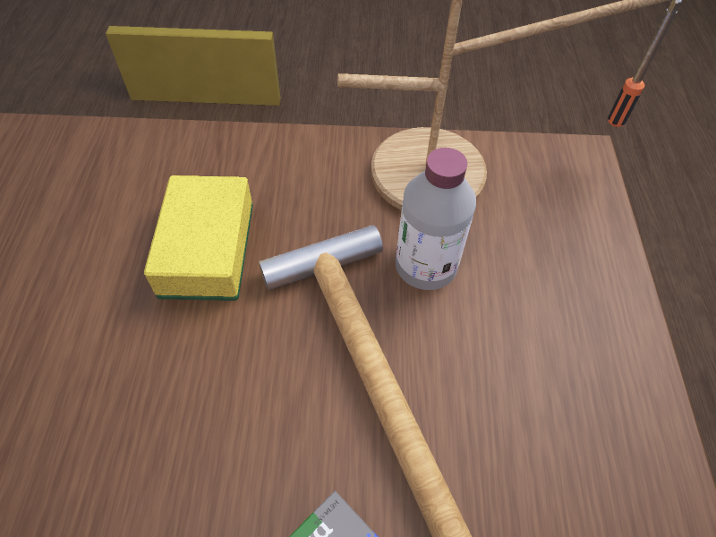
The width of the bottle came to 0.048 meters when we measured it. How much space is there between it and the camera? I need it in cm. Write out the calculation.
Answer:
True size ≈ 4.8 cm (given)
Edge pixels: (402, 210), (469, 226)
Size in pixels = √((469 - 402)² + (226 - 210)²) = 69 px
Focal length ≈ 570 px
Distance from the camera = focal length · true size / size in pixels = 570 · 4.8 / 69 = 39.7 cm
